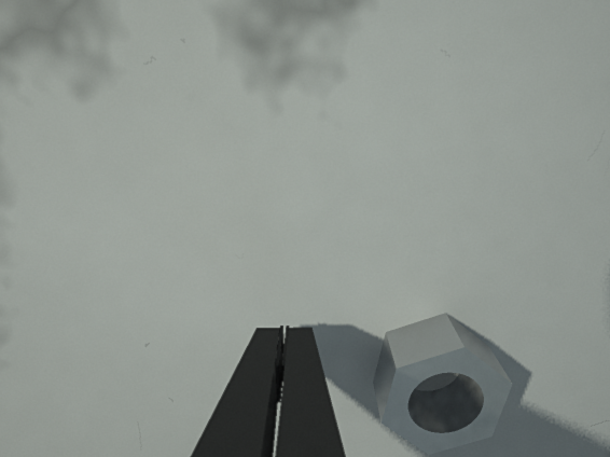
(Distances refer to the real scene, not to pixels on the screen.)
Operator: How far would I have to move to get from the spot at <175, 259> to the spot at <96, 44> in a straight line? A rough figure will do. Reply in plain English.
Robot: My estimate is 7 cm.
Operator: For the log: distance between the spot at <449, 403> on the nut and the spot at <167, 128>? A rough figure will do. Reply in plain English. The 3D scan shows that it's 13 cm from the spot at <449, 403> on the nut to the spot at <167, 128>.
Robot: No need to estimate: it's 13 cm.
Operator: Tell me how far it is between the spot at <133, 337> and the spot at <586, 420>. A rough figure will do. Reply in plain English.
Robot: It comes to 17 cm.
